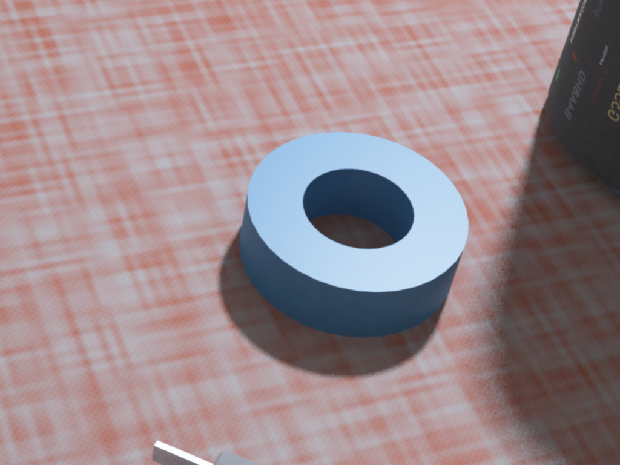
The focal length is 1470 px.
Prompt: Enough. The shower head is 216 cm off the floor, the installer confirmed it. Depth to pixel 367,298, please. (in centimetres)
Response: 39.3

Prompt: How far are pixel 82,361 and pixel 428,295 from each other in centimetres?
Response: 9.6

